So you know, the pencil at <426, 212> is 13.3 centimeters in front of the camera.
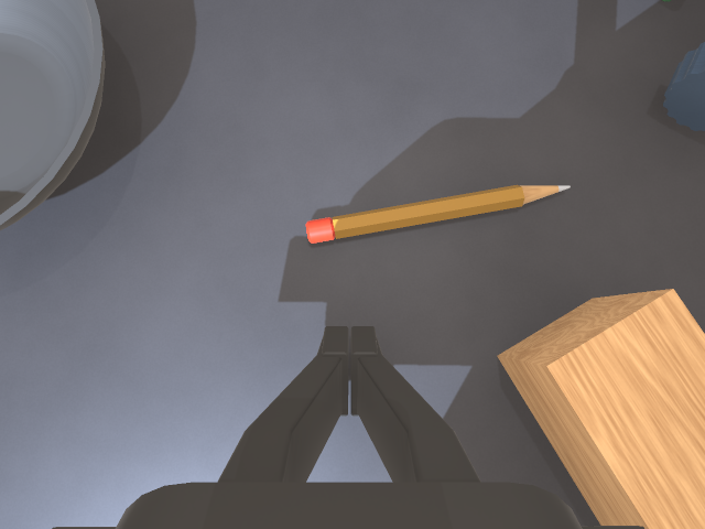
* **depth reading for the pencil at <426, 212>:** 13.3 centimeters
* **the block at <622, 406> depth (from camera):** 9.7 centimeters
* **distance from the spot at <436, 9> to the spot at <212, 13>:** 8 centimeters
